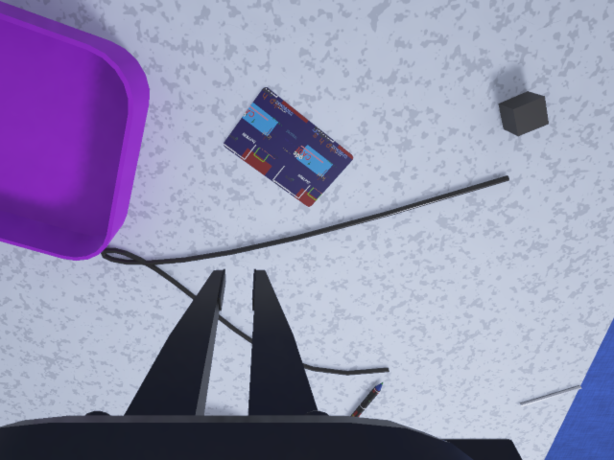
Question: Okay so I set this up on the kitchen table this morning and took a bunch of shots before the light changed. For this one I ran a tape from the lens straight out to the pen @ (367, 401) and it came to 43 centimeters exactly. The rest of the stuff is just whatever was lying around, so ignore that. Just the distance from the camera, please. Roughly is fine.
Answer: 43 centimeters

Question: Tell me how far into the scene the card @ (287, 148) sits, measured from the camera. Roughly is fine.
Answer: around 30 centimeters

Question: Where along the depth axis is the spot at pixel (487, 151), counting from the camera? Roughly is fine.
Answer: around 31 centimeters

